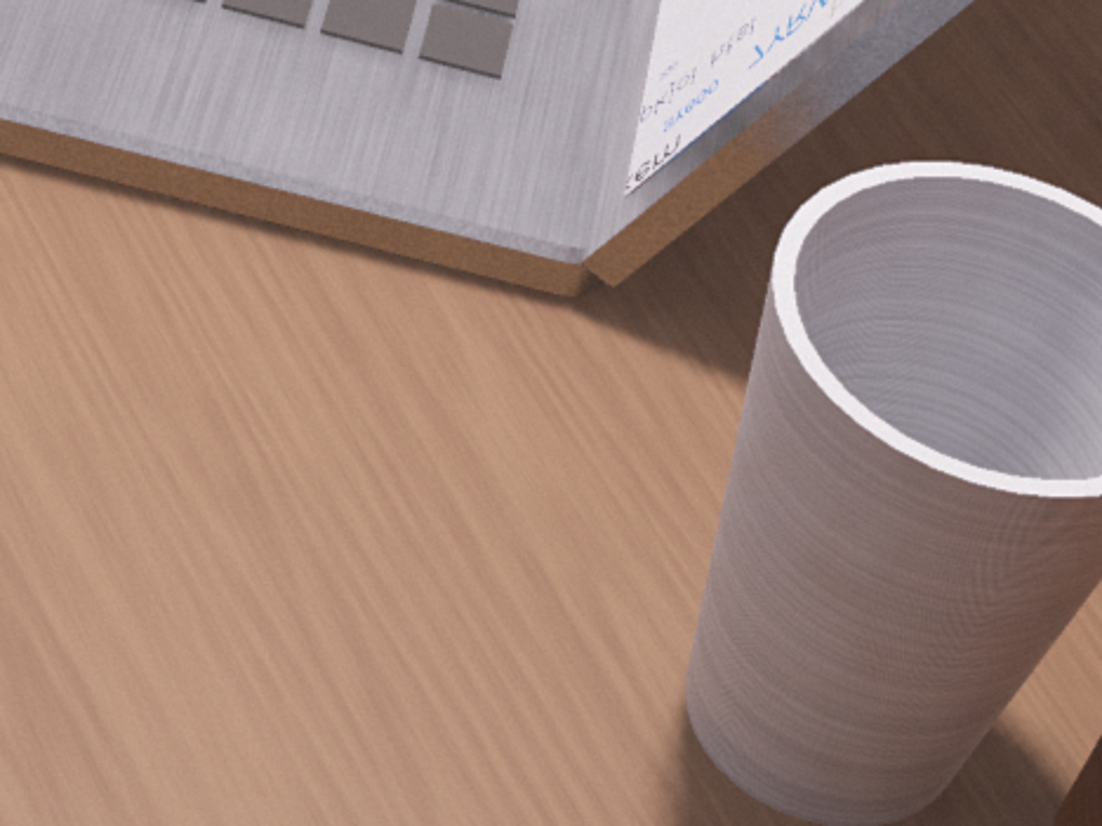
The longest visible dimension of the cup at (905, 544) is 10.4 centimetres.
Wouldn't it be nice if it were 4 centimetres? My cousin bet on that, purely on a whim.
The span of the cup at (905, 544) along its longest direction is 10.4 centimetres.
